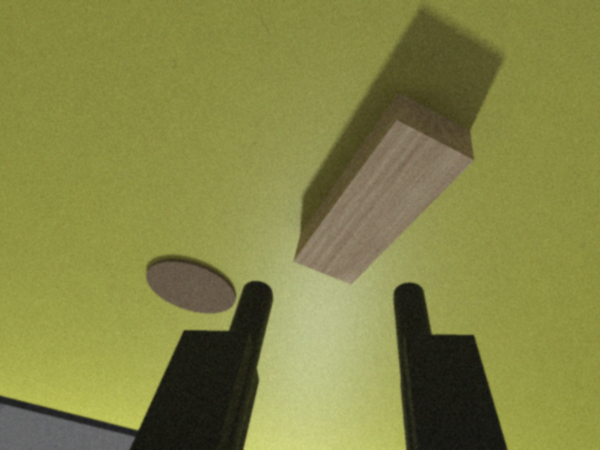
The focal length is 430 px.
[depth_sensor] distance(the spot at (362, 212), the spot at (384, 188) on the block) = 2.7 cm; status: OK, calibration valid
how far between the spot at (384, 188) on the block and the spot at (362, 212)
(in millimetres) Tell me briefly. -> I get 27 mm.
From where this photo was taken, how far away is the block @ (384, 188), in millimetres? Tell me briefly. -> Depth: 272 mm.
